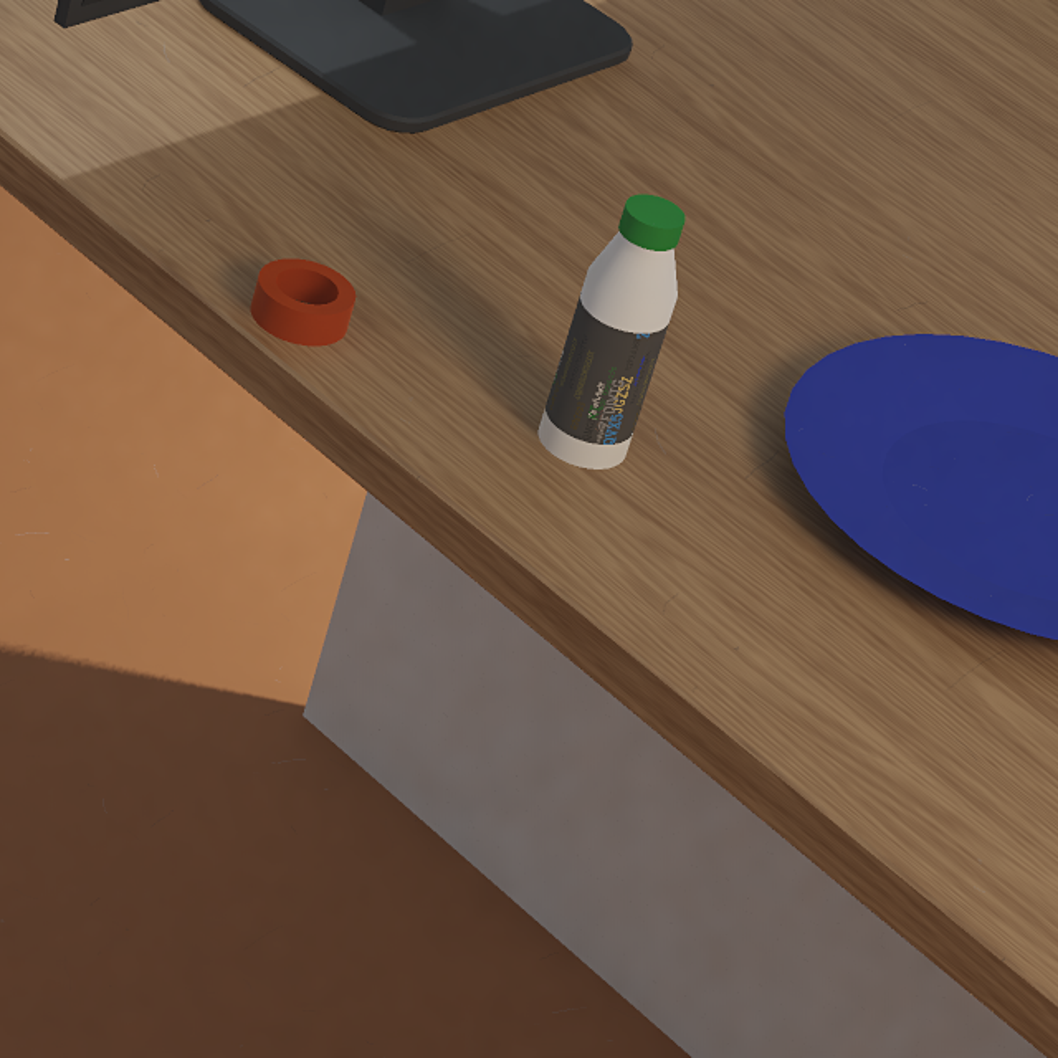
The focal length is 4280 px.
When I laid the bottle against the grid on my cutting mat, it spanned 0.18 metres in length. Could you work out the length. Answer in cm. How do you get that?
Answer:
Actual span: about 18.0 cm (your figure)
Answer: 18.0 cm
